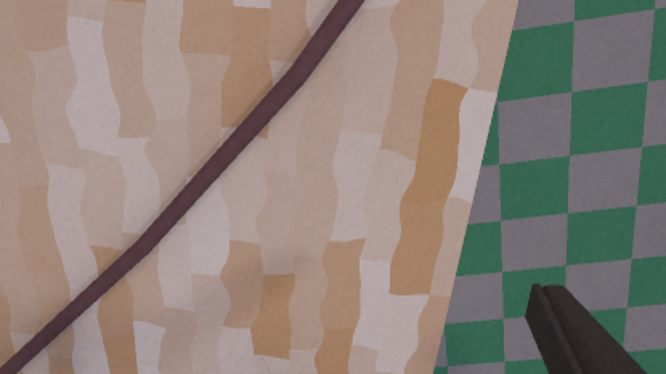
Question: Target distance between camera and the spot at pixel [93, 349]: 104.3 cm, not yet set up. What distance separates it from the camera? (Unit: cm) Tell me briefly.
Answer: 21.5cm or so.

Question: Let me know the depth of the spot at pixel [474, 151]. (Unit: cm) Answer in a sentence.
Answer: The camera is 17.9cm from the spot at pixel [474, 151].

